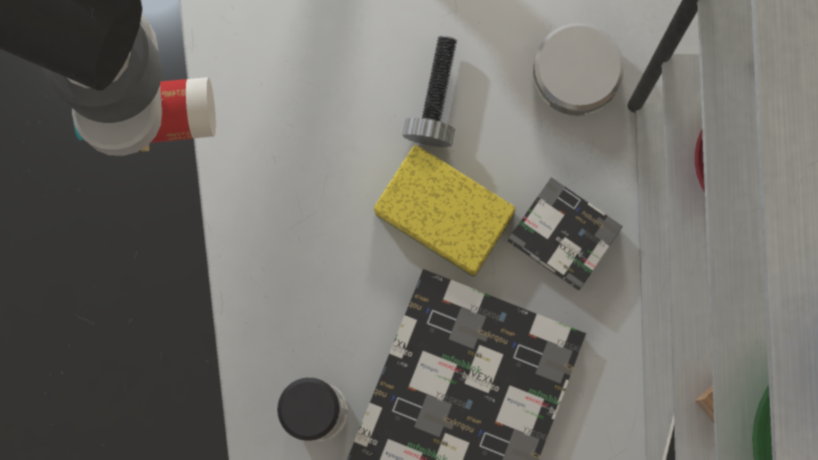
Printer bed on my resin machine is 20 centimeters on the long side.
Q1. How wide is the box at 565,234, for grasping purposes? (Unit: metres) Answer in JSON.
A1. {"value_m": 0.08}

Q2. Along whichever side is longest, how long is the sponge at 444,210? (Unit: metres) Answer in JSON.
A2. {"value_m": 0.11}

